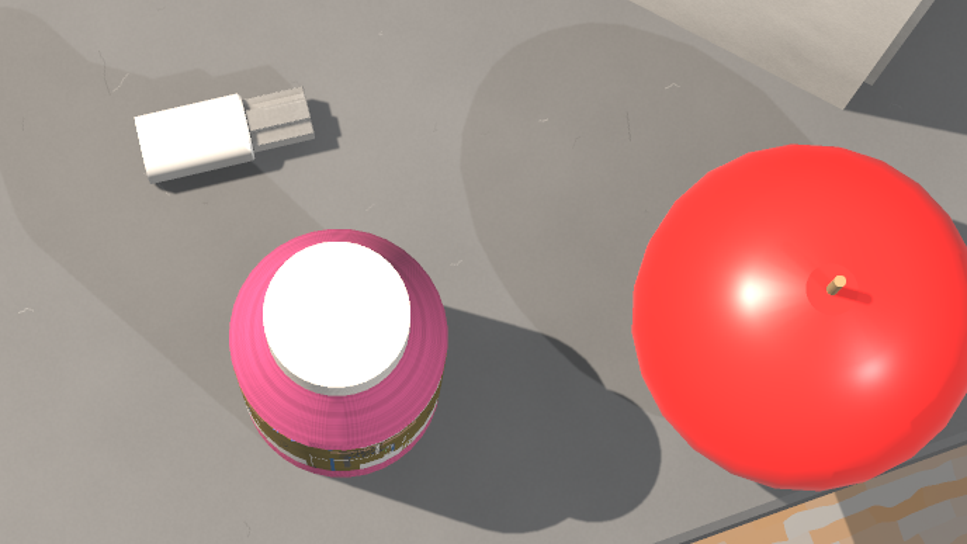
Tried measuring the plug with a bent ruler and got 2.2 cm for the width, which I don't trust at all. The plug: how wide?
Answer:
1.6 cm
